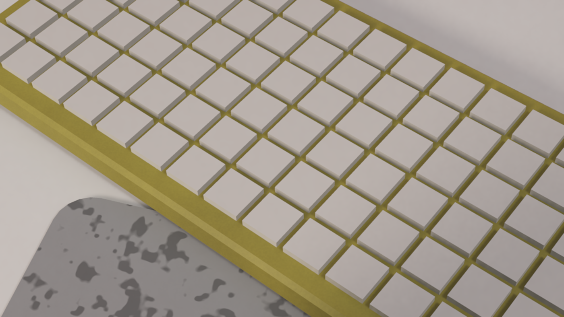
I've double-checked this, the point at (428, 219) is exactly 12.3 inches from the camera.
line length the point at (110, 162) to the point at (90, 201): 0.7 inches
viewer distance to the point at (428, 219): 12.3 inches
